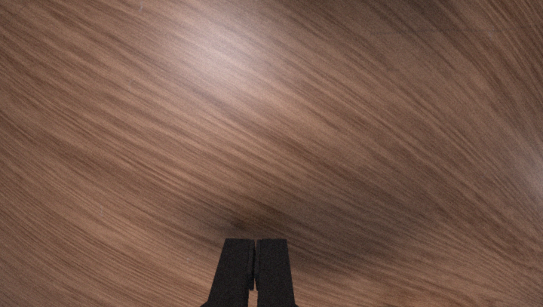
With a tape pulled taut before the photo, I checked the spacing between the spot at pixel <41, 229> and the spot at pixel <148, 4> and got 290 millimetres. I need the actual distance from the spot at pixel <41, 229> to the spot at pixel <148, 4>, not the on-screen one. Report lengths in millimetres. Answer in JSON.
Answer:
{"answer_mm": 290}
